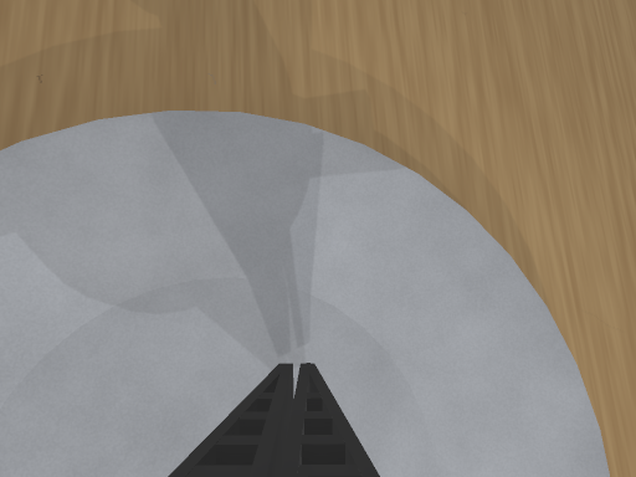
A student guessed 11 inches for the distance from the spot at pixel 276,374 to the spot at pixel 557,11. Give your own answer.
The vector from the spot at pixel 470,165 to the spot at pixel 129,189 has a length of 5.1 inches.
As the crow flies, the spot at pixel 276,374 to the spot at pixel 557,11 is 8.4 inches.
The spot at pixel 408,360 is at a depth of 5.4 inches.
